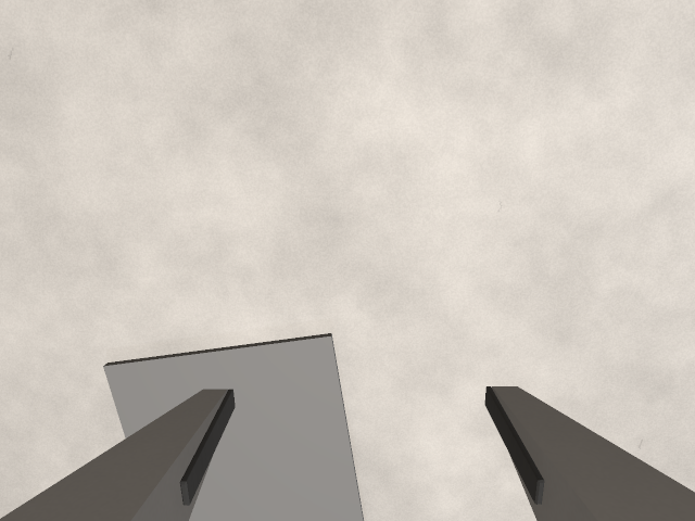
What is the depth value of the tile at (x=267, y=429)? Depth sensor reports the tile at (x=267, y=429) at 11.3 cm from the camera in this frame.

11.3 cm

